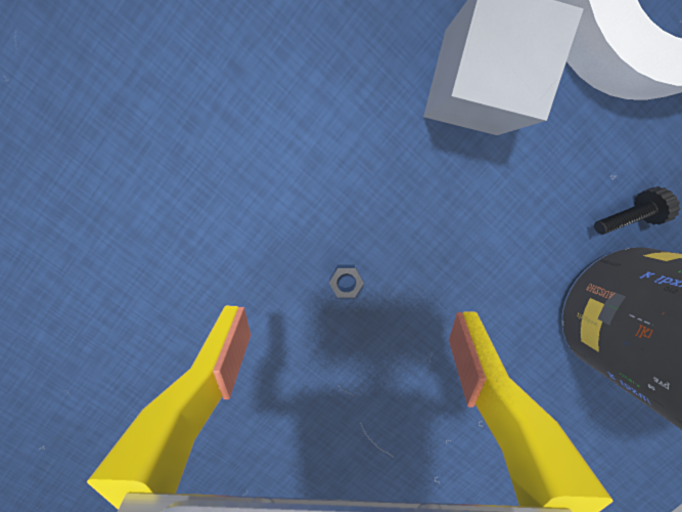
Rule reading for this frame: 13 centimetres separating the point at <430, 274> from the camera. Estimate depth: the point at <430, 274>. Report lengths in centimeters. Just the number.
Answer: 13
